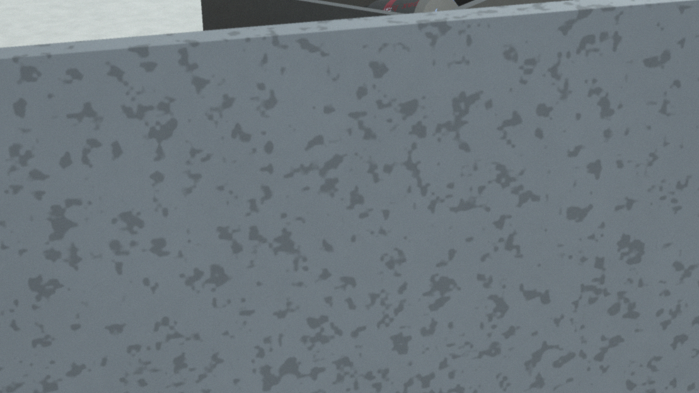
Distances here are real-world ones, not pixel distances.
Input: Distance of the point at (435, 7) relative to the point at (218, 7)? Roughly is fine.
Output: 23 cm
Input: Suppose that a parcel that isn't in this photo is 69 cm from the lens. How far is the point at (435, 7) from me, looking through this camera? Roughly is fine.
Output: 115 cm
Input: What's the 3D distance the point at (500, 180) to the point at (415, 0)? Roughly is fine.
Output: 57 cm
